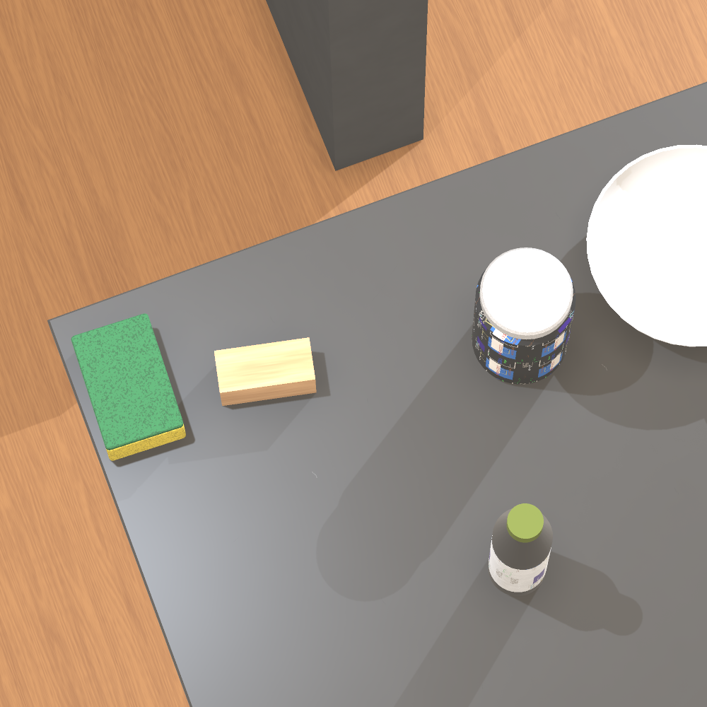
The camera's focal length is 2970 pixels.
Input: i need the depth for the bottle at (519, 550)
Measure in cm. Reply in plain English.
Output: The camera is separated from the bottle at (519, 550) by 246 centimeters.
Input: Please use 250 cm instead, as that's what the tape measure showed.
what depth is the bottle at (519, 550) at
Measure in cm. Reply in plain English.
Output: Seen from the camera, the bottle at (519, 550) lies at a depth of 250 centimeters.
